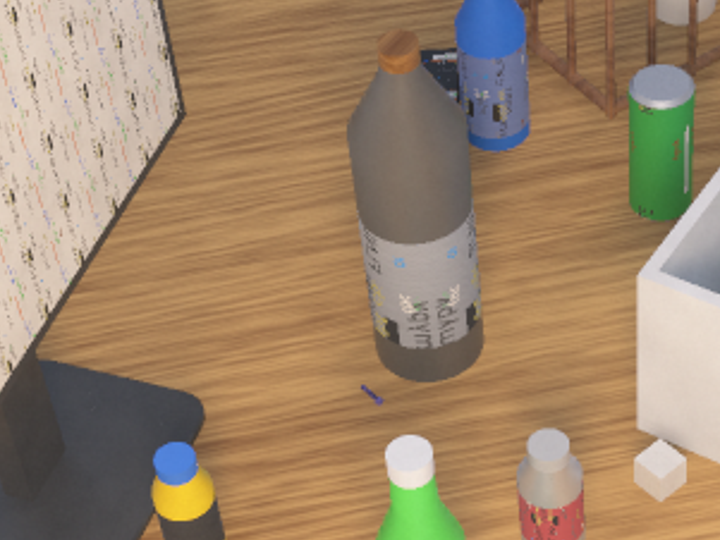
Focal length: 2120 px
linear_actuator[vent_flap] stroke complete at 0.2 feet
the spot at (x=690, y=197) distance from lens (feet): 5.8
